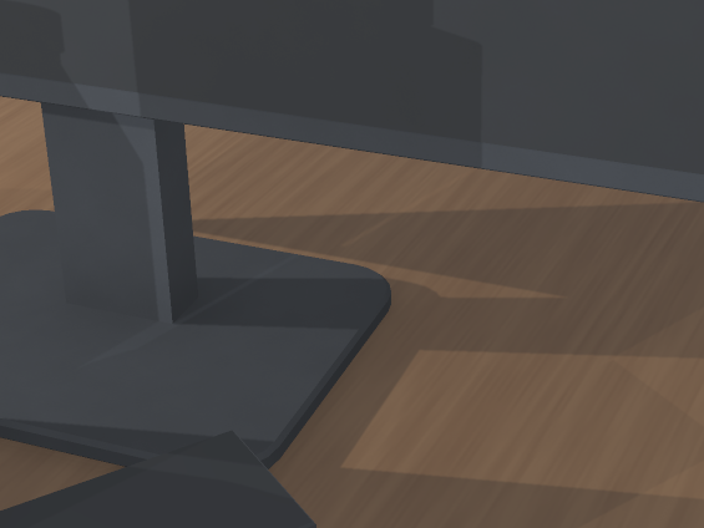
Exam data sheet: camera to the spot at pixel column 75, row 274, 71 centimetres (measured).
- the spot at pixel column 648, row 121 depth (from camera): 55.5 centimetres
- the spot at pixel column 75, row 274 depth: 71 centimetres
